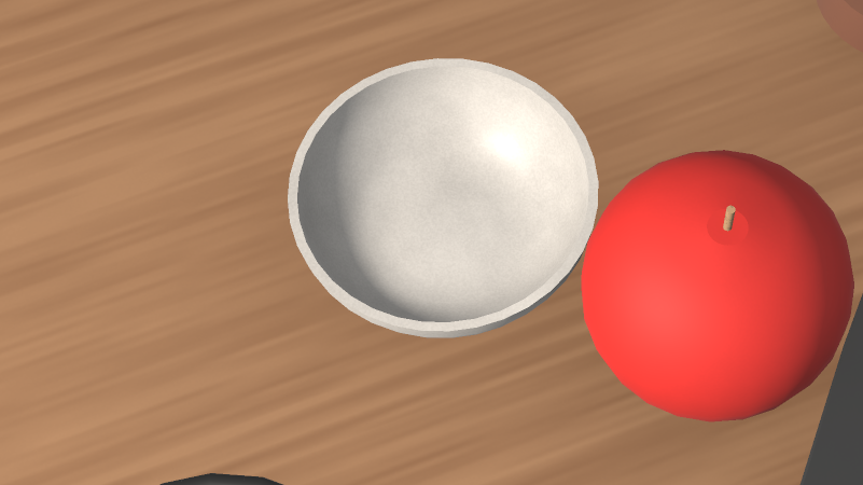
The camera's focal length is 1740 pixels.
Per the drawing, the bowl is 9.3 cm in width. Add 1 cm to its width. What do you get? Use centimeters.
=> 10.3 cm
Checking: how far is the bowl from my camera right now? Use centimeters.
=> about 55.4 cm
